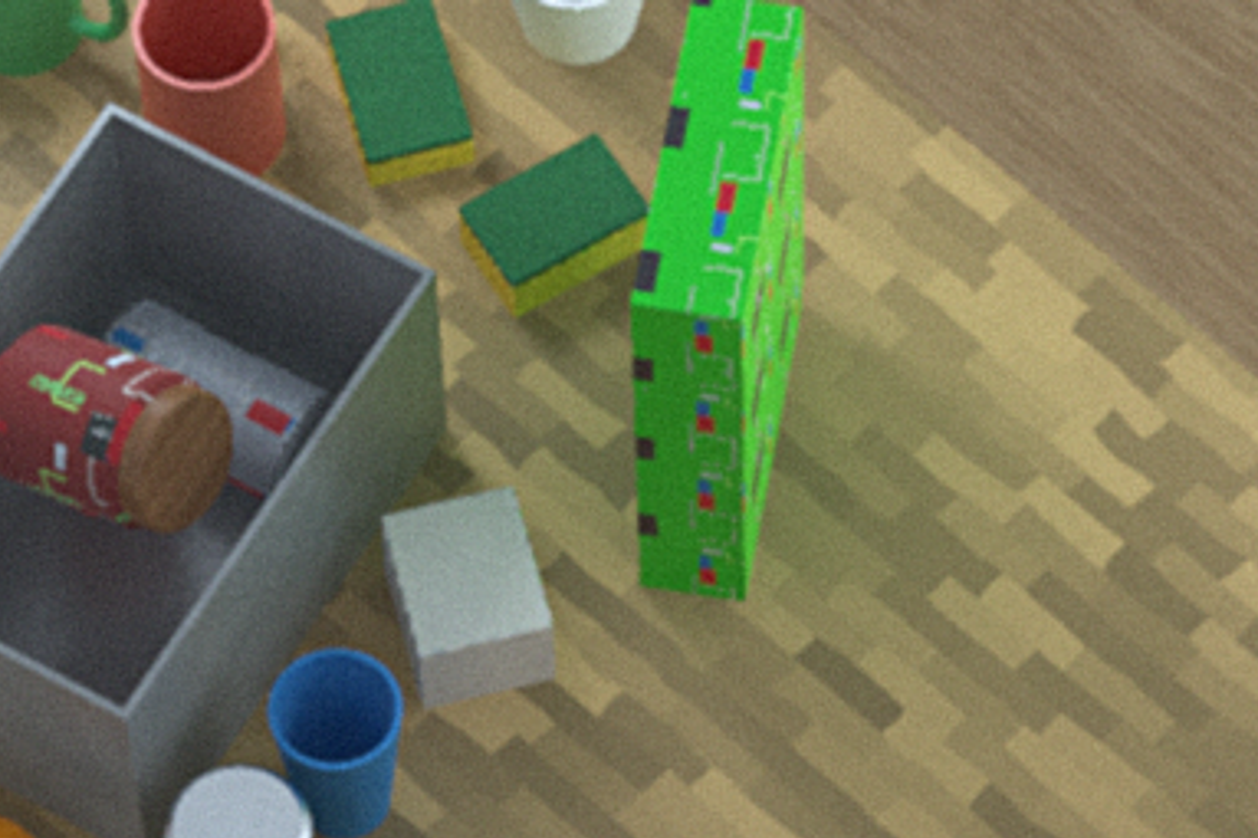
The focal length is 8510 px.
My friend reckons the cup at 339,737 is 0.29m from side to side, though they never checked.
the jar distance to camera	4.34m
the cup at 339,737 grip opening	0.06m
